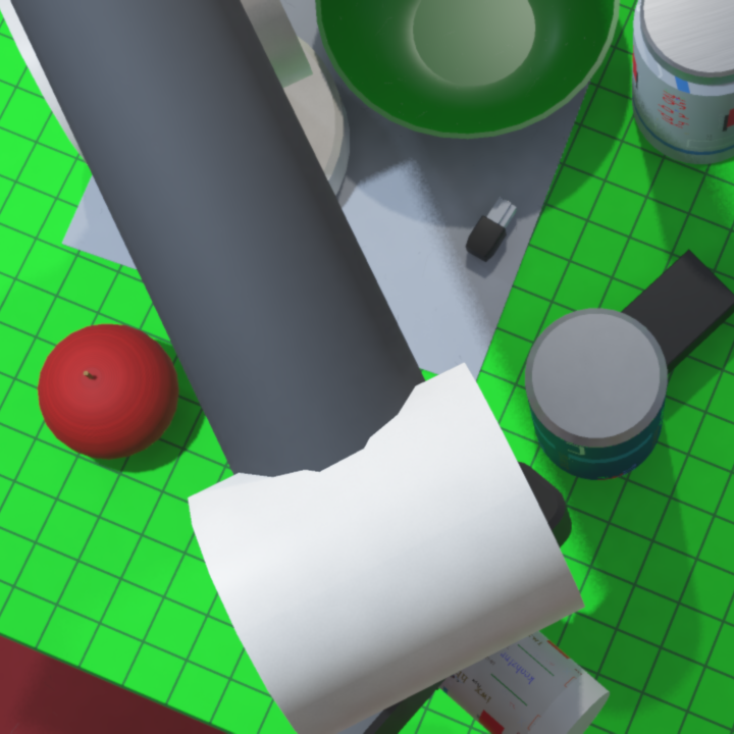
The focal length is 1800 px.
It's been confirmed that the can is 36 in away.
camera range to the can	36 in
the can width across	2.8 in
